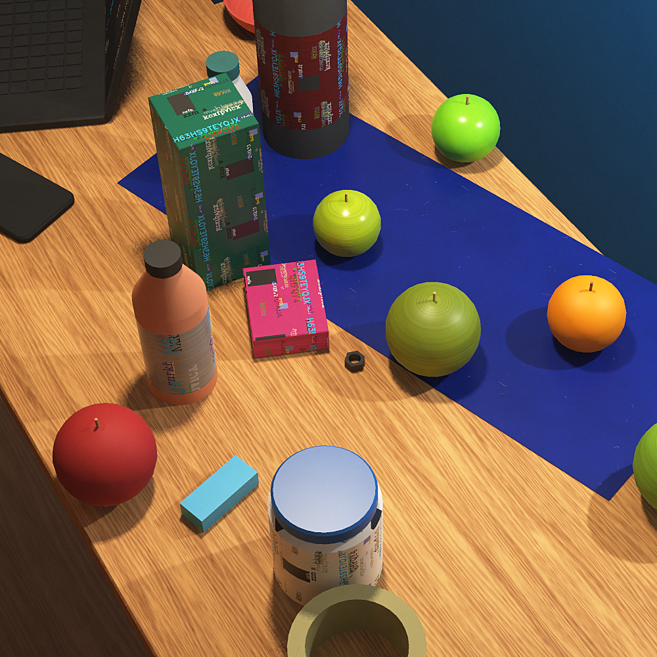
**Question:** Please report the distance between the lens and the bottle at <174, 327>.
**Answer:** I'd say 1.179 m.

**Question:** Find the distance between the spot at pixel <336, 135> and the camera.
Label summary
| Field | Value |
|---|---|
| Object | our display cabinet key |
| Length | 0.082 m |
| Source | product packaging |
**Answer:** Roughly 1.442 m.

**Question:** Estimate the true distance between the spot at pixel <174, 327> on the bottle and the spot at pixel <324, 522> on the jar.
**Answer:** They're about 0.227 m apart.

